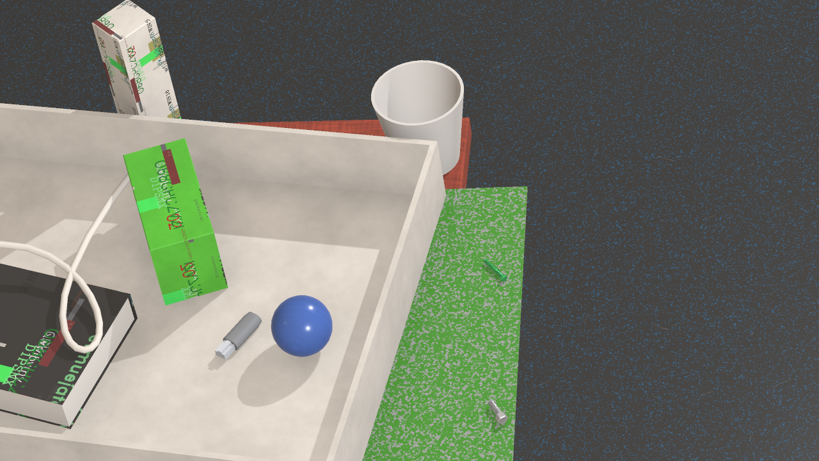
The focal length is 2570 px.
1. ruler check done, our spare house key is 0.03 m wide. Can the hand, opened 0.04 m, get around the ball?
Nope.
